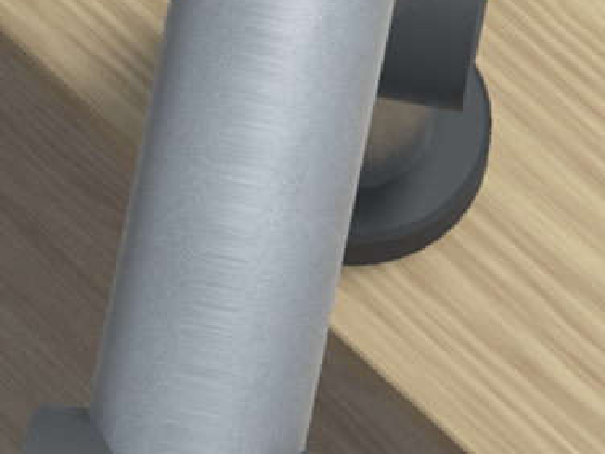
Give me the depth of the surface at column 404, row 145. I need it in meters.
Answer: 2.12 m.
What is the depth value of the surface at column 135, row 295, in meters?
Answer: 1.56 m.
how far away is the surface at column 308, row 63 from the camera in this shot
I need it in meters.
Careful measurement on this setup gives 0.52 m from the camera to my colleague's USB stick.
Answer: 1.55 m.
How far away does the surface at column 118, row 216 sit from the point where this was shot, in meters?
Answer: 2.86 m.
